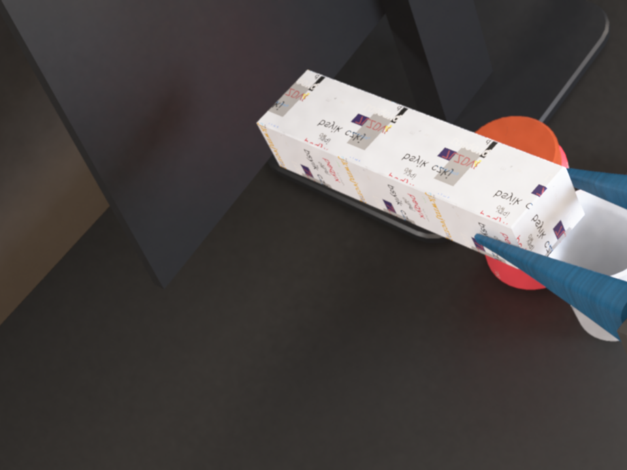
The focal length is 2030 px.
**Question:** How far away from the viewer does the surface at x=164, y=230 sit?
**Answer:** 121.1 centimeters.

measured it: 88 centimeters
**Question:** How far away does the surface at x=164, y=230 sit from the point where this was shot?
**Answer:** 88 centimeters.

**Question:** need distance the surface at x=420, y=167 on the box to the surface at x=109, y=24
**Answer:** 13.9 centimeters.

